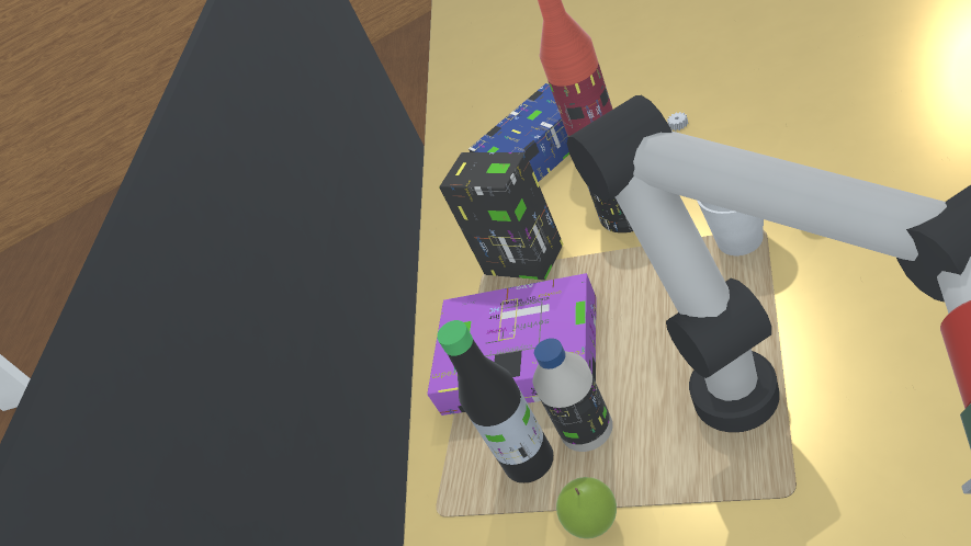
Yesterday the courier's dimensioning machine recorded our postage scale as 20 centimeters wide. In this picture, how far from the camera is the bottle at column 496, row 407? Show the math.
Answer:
Actual size ≈ 5.6 cm
Endpoints: (469, 415), (516, 386)
Apparent size = √((516 - 469)² + (415 - 386)²) = 55 px
Focal length ≈ 840 px
Distance from the camera = focal length × actual size / apparent size = 840 × 5.6 / 55 = 85.5 cm
